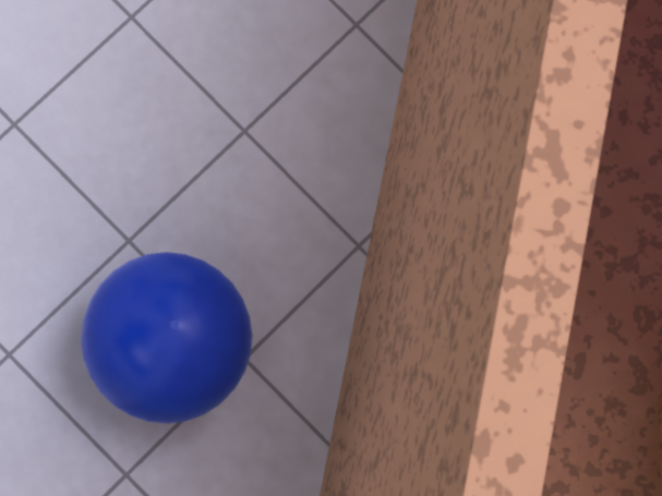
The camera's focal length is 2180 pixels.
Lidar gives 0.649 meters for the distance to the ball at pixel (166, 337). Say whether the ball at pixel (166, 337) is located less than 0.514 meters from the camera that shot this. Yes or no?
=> No
